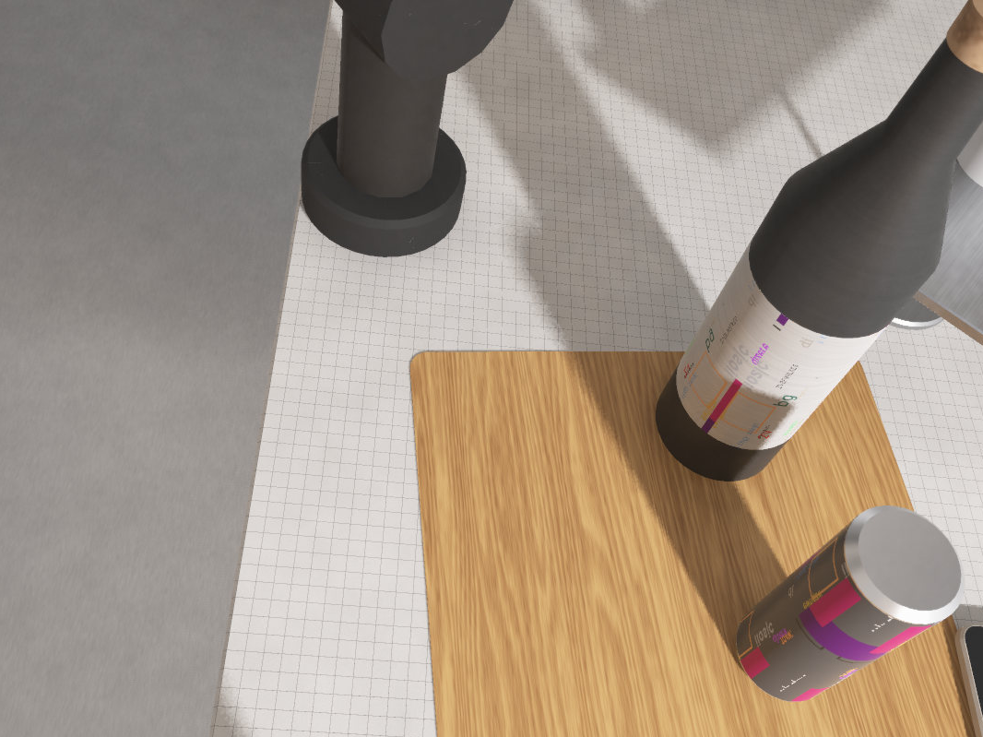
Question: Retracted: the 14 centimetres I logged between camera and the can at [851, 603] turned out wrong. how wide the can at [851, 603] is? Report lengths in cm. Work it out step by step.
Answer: Distance from the camera ≈ 43.9 cm
Edge pixels: (815, 553), (878, 658)
Size in pixels = √((878 − 815)² + (658 − 553)²) = 122 px
Focal length ≈ 990 px
True size = distance from the camera × size in pixels ÷ focal length = 43.9 × 122 ÷ 990 = 5.4 cm
